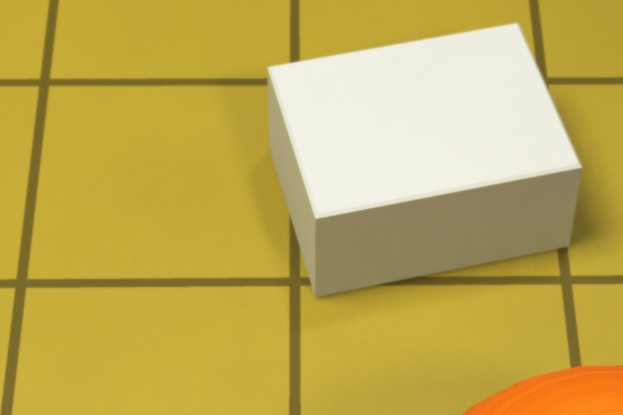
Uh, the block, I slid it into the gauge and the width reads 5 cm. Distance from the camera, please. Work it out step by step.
True size ≈ 5.0 cm (as stated)
Edges: (281, 184), (563, 127)
Size in pixels = sqrt((563 - 281)^2 + (184 - 127)^2) = 288 px
Focal length ≈ 1910 px
Depth = focal length * true size / size in pixels = 1910 * 5.0 / 288 = 33.2 cm
